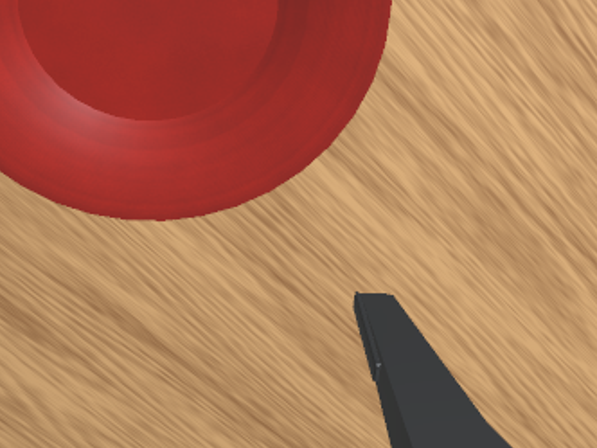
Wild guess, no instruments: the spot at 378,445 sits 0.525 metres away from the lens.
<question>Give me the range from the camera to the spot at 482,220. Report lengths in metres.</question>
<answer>0.339 metres</answer>
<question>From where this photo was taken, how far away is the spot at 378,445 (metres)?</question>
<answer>0.405 metres</answer>
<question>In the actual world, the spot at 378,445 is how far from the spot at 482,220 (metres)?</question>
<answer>0.125 metres</answer>
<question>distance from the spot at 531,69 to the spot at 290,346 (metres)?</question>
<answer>0.147 metres</answer>
